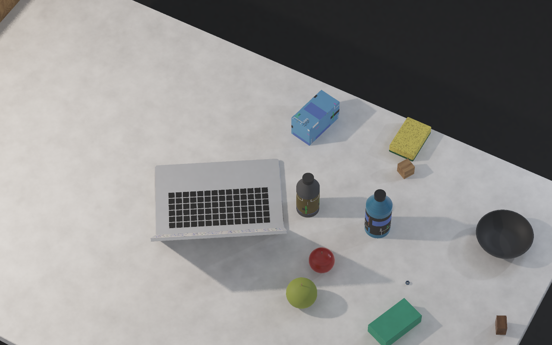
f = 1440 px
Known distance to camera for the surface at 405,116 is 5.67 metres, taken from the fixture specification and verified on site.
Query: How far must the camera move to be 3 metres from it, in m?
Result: That comes to 2.67 metres.
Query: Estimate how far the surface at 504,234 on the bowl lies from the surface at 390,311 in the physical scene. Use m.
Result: Straight line: 0.47 metres.
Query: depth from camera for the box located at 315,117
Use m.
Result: It's 4.62 metres away.
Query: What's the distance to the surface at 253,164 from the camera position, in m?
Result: Depth: 4.61 metres.
